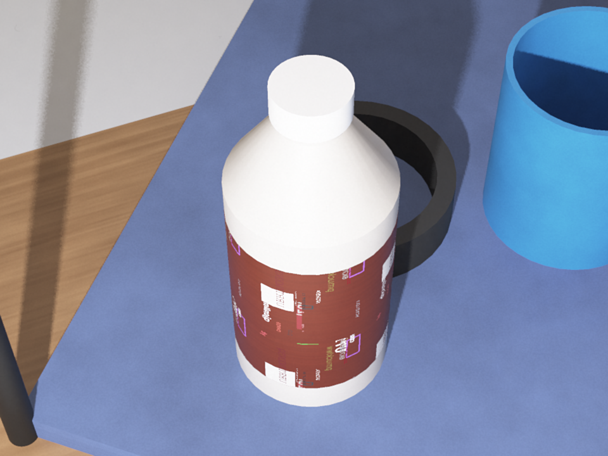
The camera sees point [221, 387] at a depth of 535 mm.
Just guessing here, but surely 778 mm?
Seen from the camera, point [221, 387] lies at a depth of 535 mm.
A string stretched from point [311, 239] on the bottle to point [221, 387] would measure 121 mm.
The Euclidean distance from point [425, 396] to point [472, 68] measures 204 mm.
